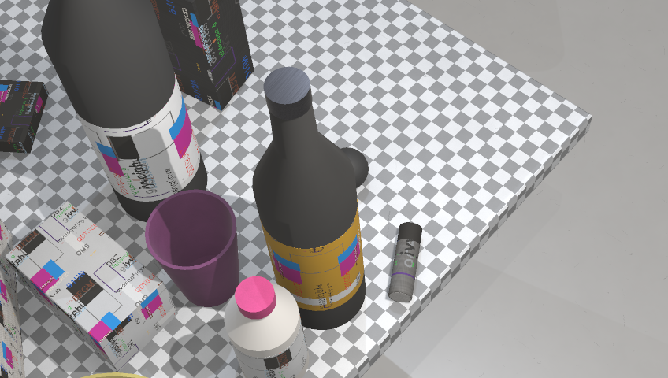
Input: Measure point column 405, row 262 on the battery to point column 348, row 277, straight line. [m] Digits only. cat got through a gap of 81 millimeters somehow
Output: 0.085
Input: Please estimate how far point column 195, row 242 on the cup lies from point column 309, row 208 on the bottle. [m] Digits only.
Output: 0.219
